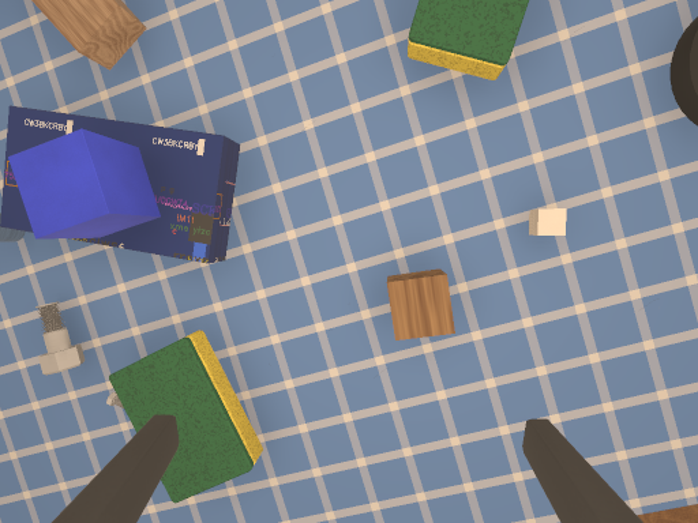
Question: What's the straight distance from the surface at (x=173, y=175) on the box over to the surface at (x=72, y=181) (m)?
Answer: About 0.06 meters apart.

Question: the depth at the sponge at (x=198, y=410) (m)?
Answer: Looks like 0.281 meters.

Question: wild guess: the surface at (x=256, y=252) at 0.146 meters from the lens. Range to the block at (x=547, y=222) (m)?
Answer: Estimated at 0.253 meters.

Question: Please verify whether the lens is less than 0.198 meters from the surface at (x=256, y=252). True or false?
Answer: false

